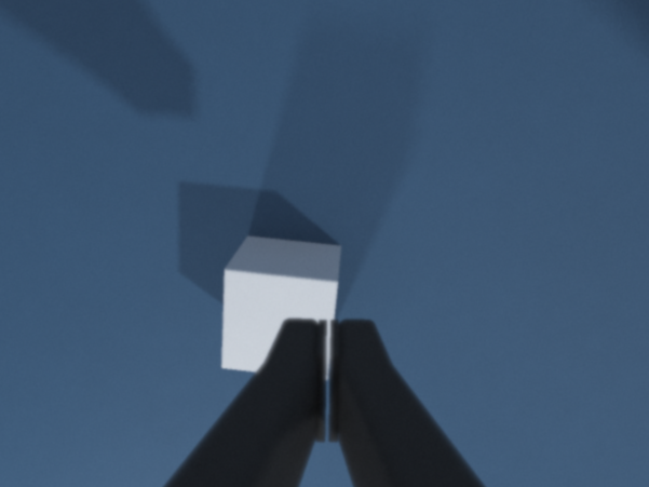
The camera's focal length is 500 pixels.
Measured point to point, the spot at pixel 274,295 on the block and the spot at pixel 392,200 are 6.4 cm apart.
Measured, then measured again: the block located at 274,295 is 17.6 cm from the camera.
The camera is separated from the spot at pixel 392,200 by 20.4 cm.
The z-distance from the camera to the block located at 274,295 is 17.6 cm.
